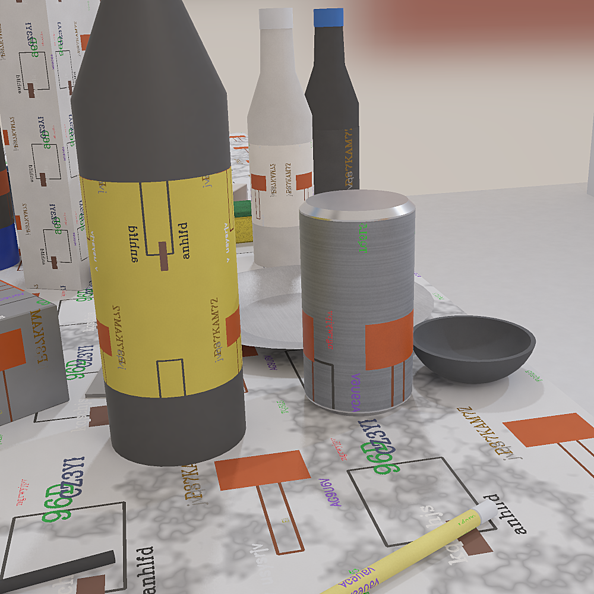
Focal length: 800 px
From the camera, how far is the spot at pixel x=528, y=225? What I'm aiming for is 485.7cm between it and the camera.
The spot at pixel x=528, y=225 sits about 456cm away.
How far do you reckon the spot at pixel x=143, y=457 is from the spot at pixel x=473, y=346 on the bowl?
My estimate is 23.9cm.
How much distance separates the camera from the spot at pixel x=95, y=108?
Its depth is about 36.2cm.
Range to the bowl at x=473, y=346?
Somewhere near 53.8cm.
